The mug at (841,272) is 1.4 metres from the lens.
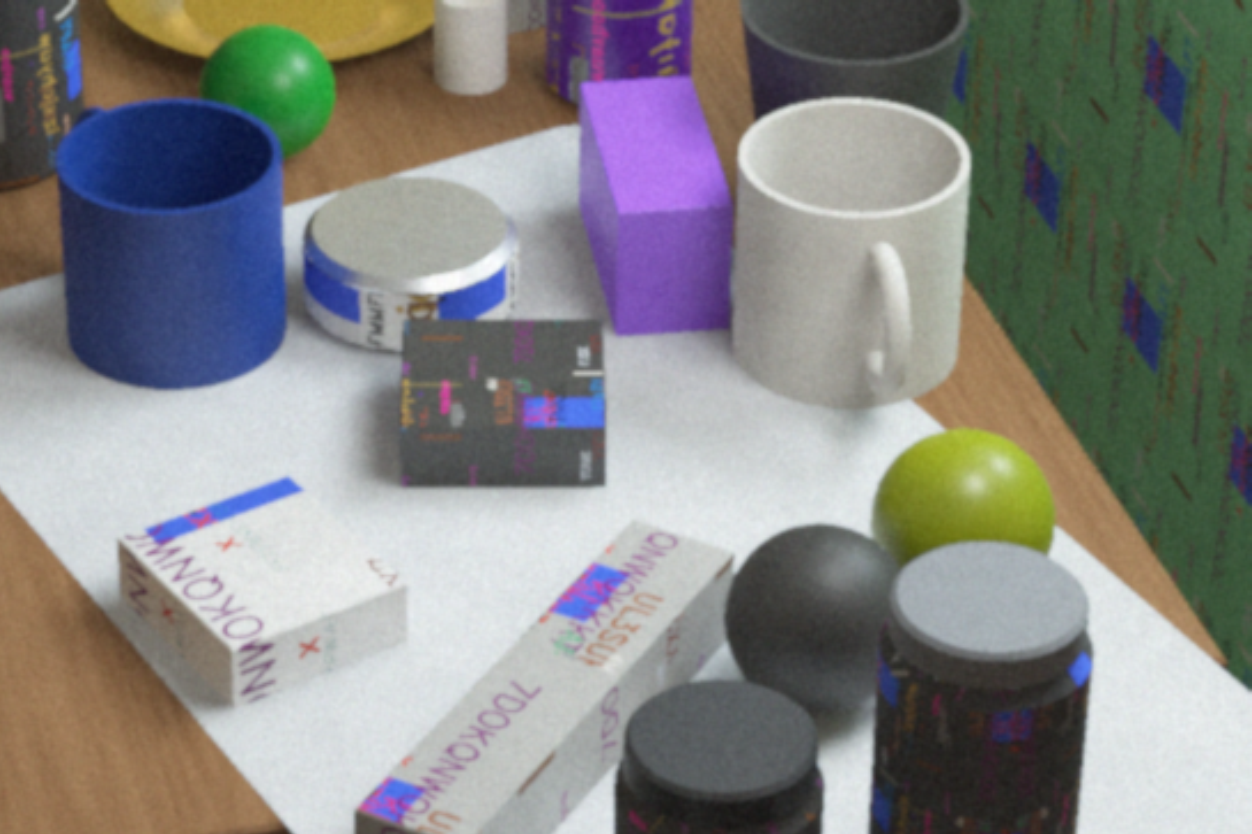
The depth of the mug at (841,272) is 1.4 metres.
